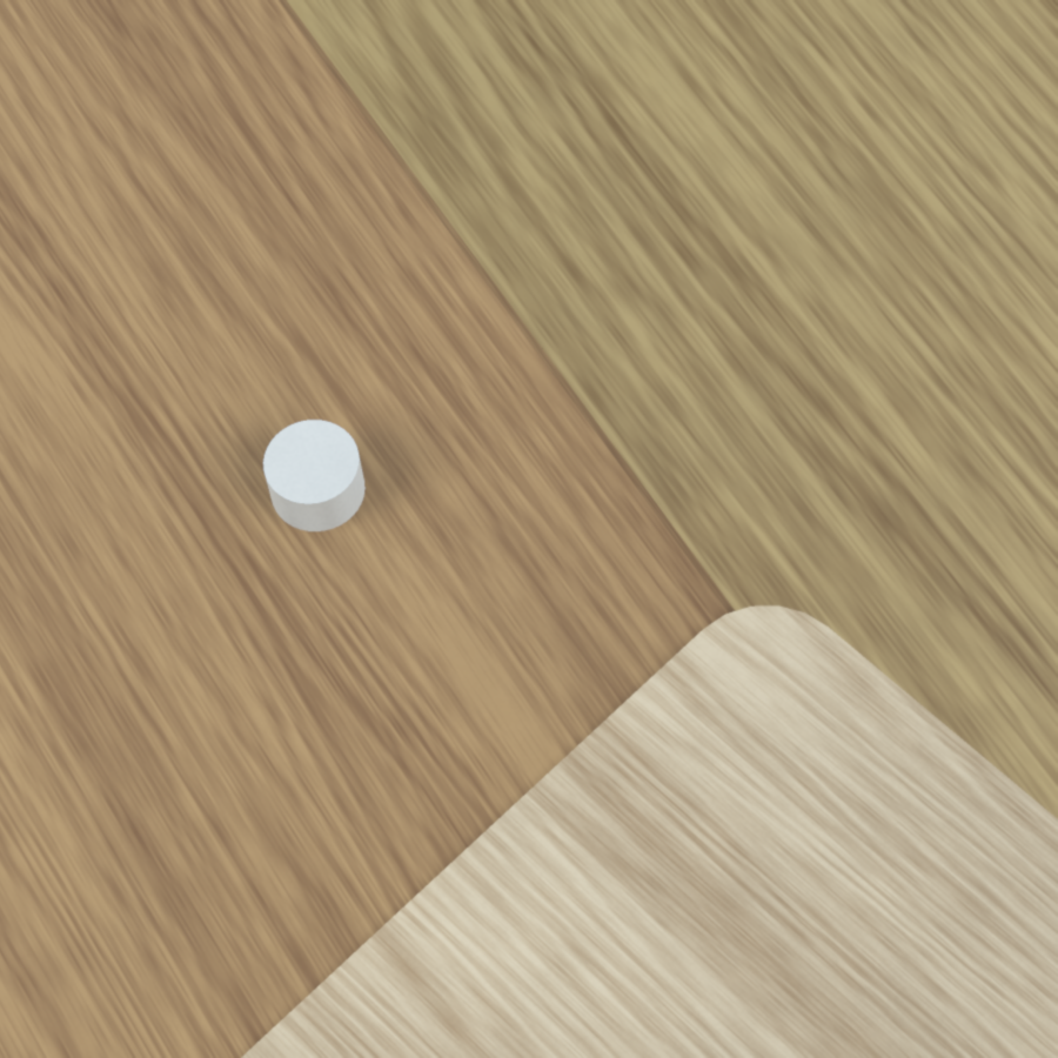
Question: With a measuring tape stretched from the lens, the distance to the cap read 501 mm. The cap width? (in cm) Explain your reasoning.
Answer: Depth = 50.1 cm (from the question)
Edge pixels: (268, 487), (360, 464)
Size in the image = sqrt((360 - 268)^2 + (487 - 464)^2) = 95 px
Focal length ≈ 3210 px
Real size = depth * size in the image / focal length = 50.1 * 95 / 3210 = 1.5 cm
